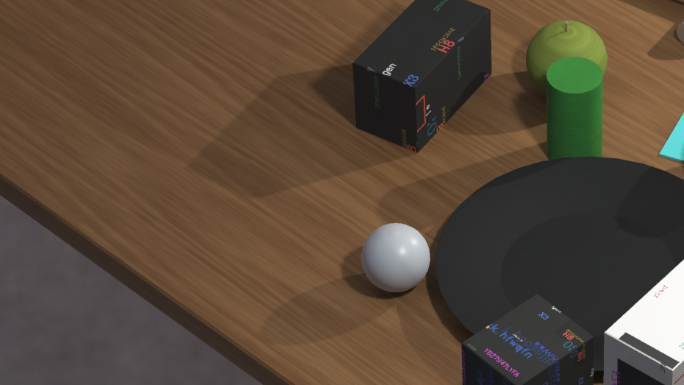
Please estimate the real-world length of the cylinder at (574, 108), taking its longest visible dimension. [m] Somewhere around 0.09 m.
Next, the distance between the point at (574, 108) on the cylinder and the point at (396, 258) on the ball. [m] Just about 0.22 m.
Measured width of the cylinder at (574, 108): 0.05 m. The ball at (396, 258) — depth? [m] 2.73 m from the camera.
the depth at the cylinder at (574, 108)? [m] 2.84 m.
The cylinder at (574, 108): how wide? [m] 0.05 m
